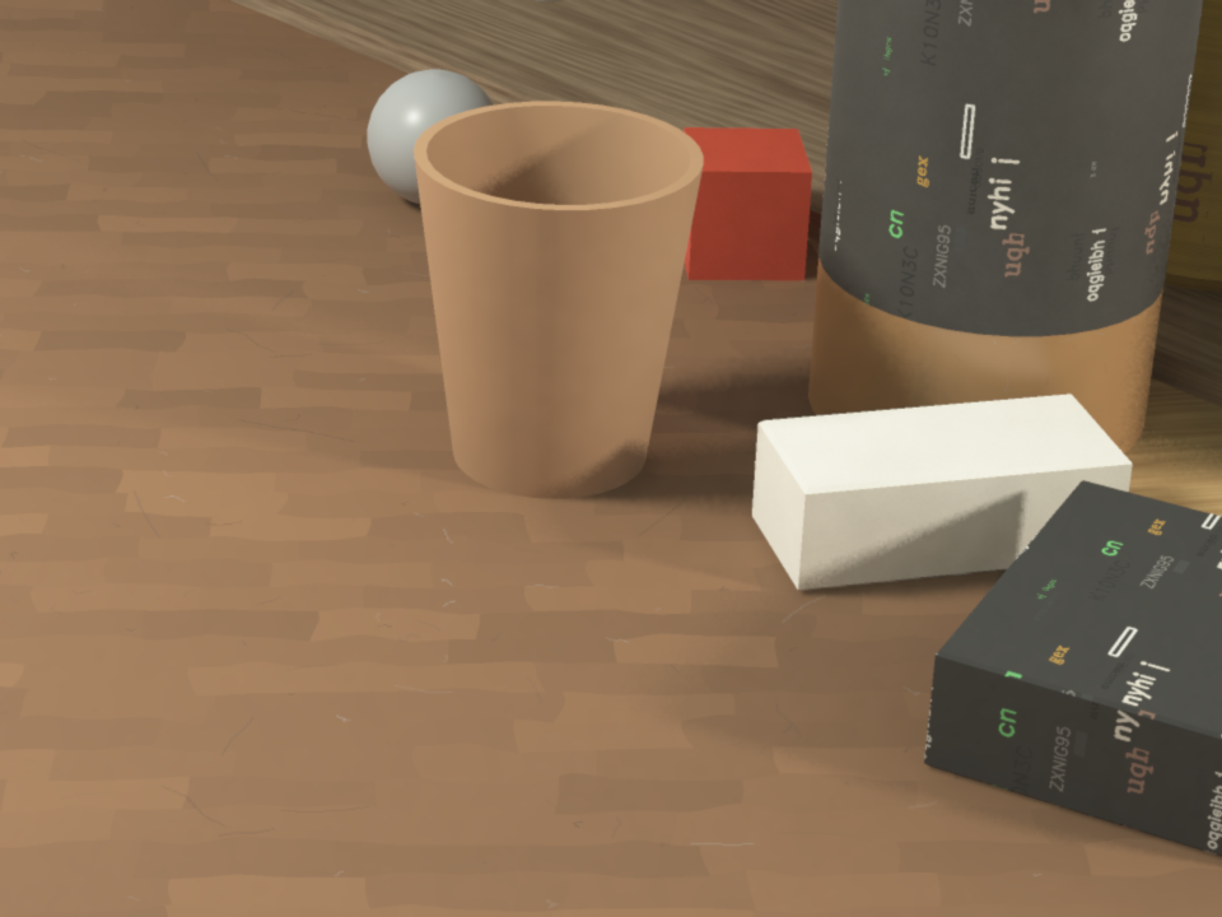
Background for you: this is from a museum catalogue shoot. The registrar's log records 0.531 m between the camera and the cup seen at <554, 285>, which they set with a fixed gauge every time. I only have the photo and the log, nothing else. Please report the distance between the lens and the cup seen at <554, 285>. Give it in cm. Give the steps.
Depth ≈ 53.1 cm (your figure)
Answer: 53.1 cm
